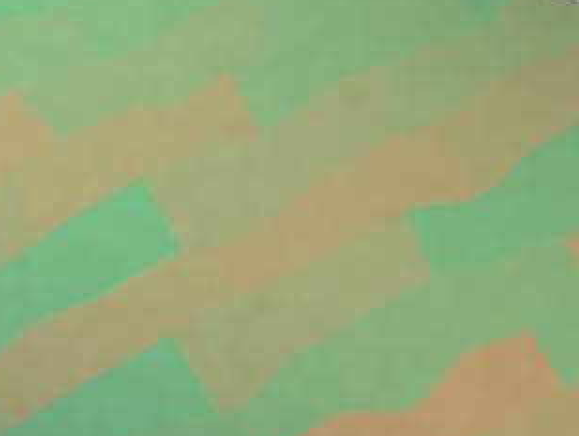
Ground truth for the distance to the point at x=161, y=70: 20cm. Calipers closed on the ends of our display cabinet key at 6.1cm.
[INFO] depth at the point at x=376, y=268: 19cm.
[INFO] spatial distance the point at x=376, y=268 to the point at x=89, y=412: 5.1cm.
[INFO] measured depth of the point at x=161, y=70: 20cm.
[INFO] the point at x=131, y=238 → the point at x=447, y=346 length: 5.4cm.
